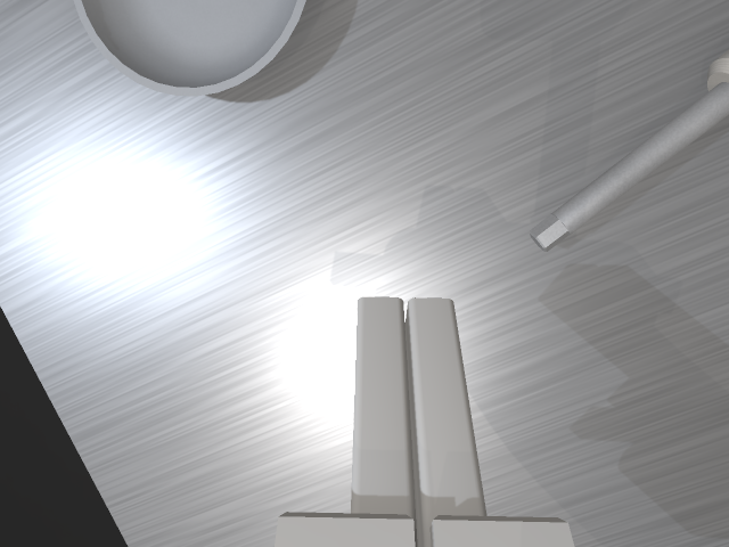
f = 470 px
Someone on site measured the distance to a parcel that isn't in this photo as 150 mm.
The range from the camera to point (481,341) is 189 mm.
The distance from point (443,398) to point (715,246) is 145 mm.
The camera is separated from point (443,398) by 91 mm.
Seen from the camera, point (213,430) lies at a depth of 209 mm.
